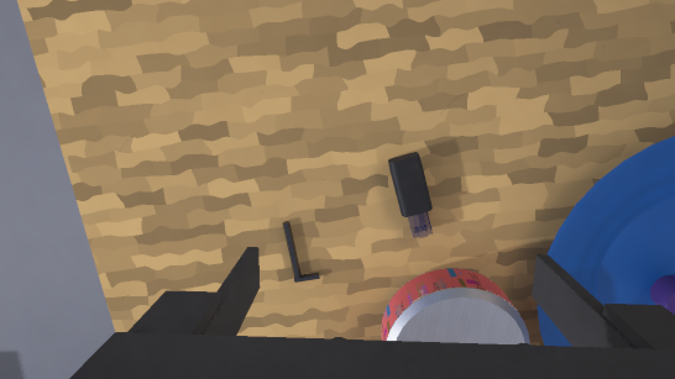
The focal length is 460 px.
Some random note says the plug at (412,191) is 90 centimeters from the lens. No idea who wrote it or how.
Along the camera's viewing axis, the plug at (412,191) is 26.3 centimeters out.
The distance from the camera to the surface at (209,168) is 27.4 centimeters.
